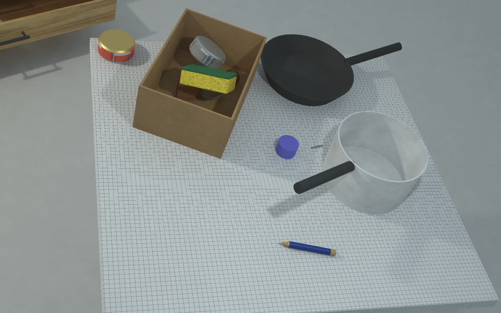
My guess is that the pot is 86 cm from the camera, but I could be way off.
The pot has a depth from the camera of 148 cm.
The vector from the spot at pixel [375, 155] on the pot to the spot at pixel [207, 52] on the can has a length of 45 cm.
